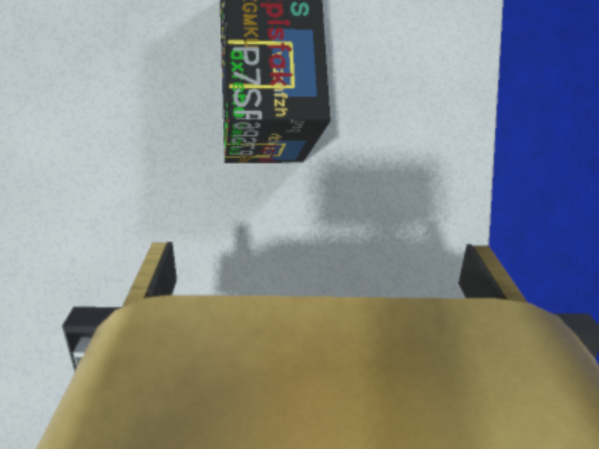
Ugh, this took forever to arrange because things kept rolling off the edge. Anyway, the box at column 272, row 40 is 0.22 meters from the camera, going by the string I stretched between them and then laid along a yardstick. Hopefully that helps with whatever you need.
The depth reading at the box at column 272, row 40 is 0.22 meters.
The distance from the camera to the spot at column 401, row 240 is 0.29 meters.
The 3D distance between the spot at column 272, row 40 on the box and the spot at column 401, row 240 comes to 0.14 meters.
